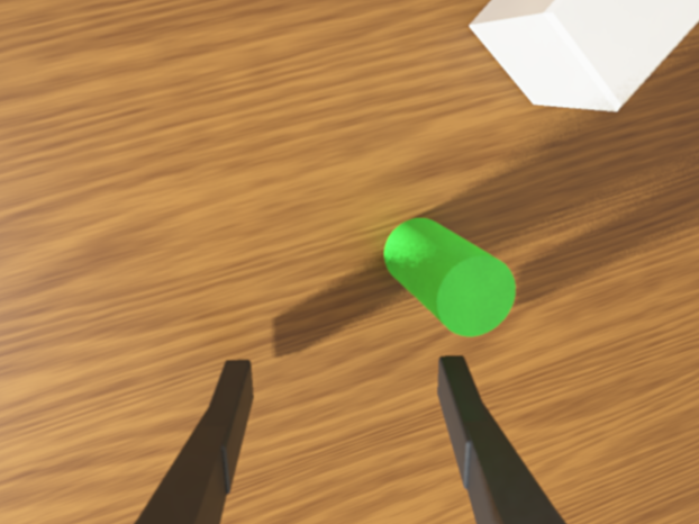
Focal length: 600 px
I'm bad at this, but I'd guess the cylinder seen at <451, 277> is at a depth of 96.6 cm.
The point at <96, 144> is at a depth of 13.9 cm.
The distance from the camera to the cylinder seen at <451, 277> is 13.1 cm.
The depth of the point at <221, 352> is 16.2 cm.
